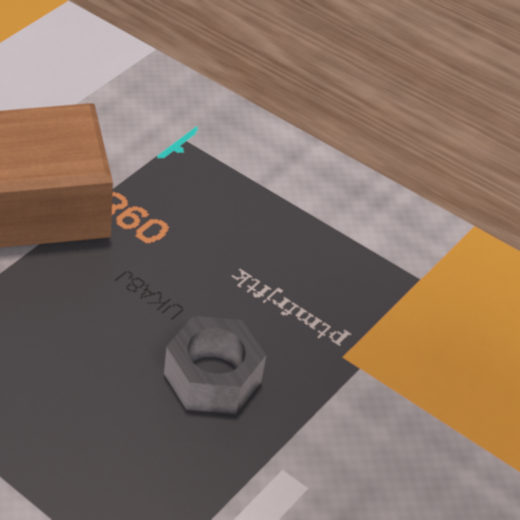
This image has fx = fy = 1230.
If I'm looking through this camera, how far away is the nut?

23.6 centimetres.

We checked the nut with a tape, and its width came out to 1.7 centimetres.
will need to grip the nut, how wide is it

1.7 centimetres.

